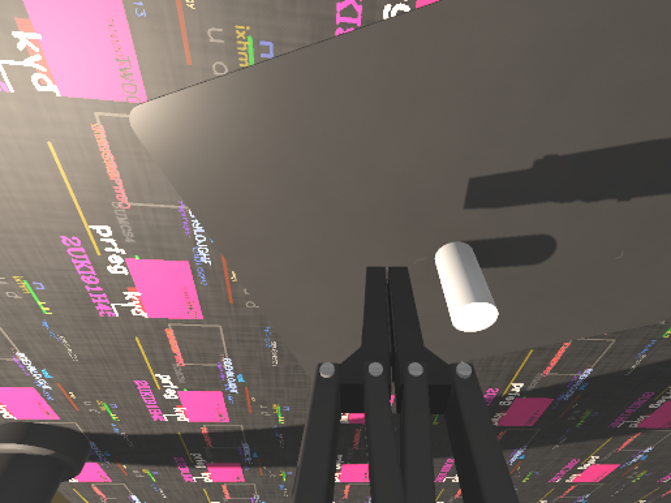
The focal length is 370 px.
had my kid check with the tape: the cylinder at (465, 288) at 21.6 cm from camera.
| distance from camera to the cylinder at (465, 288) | 21.6 cm |
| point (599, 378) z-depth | 36.1 cm |
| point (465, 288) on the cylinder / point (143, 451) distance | 45.3 cm |
